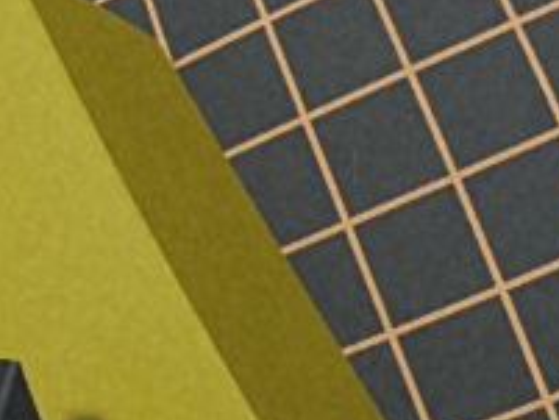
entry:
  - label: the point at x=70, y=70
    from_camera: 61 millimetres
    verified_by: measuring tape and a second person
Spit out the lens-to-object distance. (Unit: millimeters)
Seen from the camera, the point at x=70, y=70 lies at a depth of 61 millimetres.
